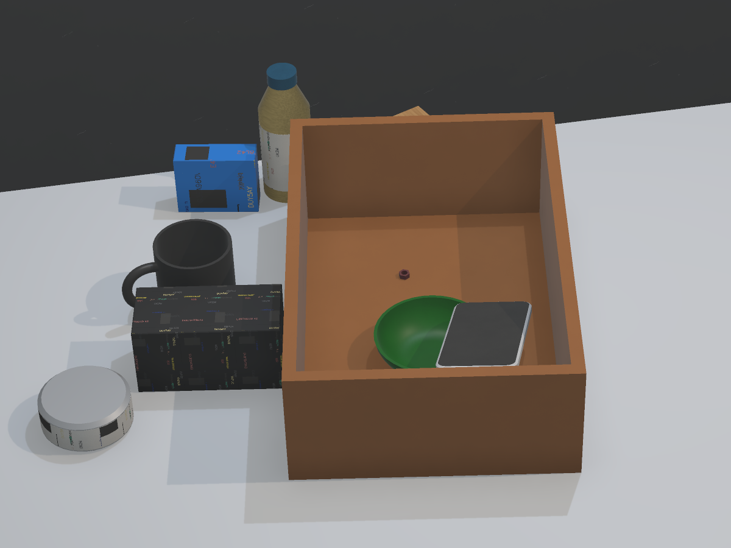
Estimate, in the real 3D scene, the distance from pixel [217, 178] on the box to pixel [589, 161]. 0.39 m
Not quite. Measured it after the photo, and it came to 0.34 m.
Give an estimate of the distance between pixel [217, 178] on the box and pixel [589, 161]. 0.34 m
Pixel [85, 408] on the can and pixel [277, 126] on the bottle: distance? 0.33 m
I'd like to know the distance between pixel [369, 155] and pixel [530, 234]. 0.16 m
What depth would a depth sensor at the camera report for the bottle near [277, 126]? 1.86 m
